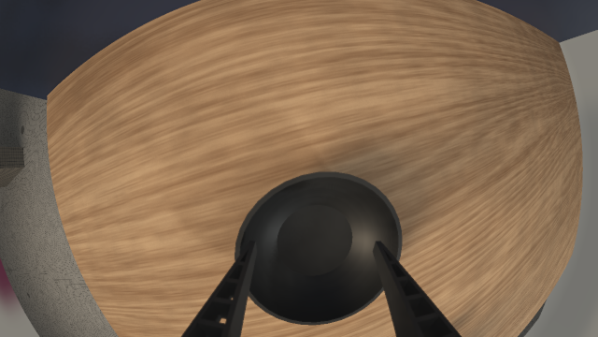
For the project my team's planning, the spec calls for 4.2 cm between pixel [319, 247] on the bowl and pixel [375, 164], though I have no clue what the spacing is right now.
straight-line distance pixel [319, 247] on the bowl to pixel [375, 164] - 7.7 cm
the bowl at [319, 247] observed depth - 15.5 cm
